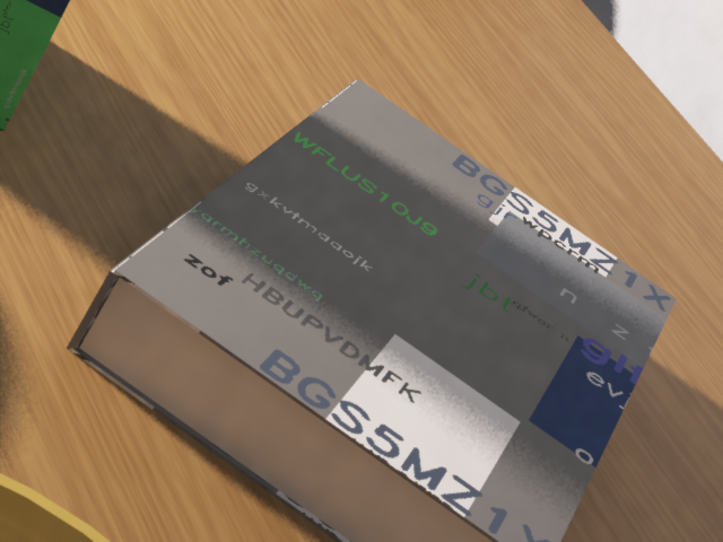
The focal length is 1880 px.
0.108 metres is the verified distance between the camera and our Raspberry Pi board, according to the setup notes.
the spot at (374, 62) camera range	0.715 metres
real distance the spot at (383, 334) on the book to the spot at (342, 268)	0.027 metres
